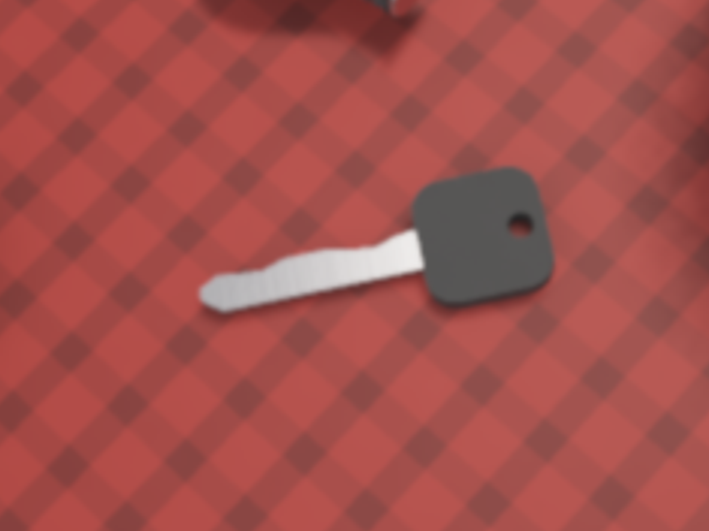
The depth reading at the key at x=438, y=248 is 26 centimetres.
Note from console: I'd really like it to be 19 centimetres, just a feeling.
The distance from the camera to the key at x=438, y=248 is 26 centimetres.
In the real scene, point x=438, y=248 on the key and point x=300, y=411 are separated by 3 centimetres, point to point.
